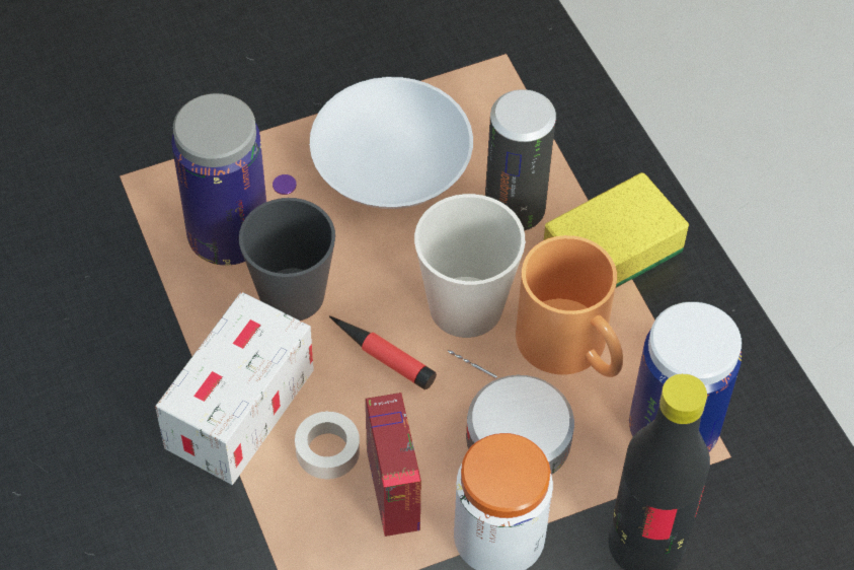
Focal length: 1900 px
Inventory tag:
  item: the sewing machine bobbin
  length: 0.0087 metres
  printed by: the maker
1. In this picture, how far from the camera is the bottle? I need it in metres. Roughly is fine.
1.3
